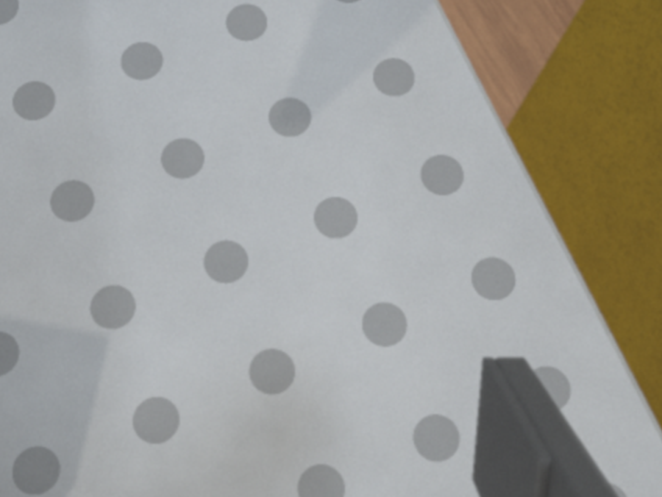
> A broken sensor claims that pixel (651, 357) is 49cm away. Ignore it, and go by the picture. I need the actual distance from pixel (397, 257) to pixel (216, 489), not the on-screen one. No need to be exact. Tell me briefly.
Around 7cm, point to point.
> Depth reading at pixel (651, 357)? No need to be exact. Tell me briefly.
Maybe 88cm.
